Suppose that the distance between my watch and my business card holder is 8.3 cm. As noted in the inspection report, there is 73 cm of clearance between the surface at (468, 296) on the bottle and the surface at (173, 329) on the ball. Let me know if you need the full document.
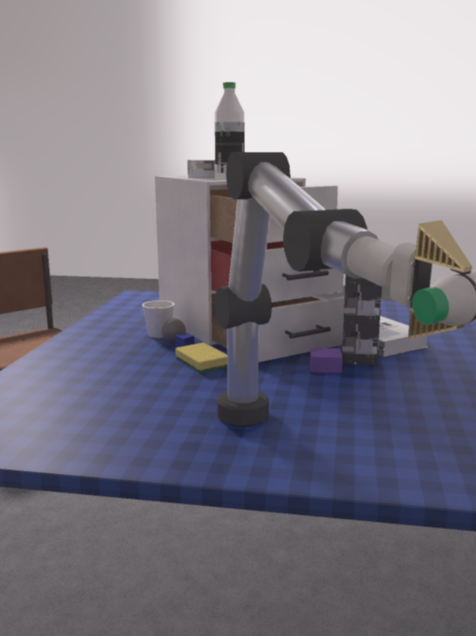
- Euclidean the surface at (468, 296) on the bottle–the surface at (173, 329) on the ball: 73 cm
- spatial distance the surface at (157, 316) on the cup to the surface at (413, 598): 86 cm
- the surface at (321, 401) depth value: 84 cm
